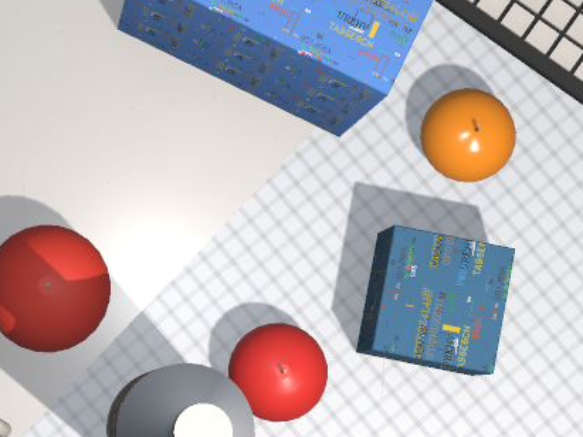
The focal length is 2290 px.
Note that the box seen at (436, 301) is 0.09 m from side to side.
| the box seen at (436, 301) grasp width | 0.09 m |
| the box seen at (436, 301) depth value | 1.48 m |
